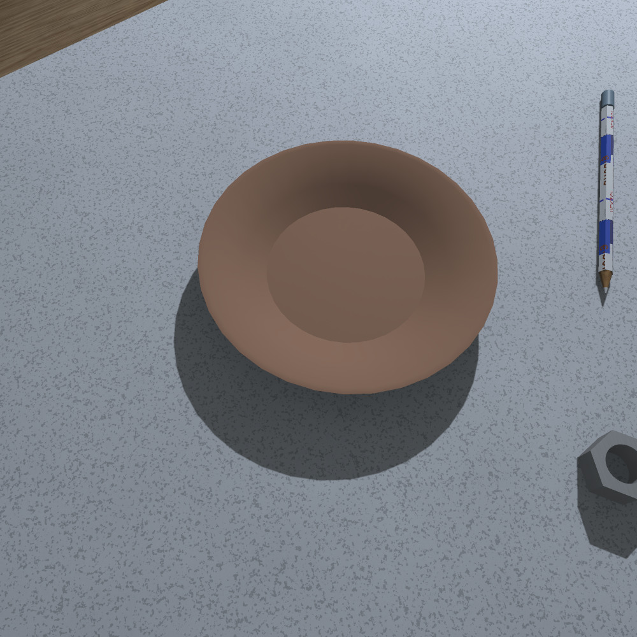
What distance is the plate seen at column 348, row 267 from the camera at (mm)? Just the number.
294
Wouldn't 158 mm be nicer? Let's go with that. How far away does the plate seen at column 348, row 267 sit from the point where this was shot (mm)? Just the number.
294
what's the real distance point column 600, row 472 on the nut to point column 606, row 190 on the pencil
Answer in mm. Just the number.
162
